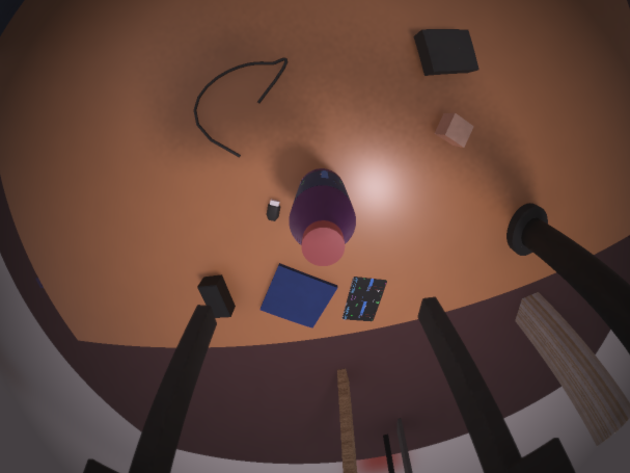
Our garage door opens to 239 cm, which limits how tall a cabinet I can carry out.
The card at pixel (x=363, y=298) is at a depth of 38 cm.
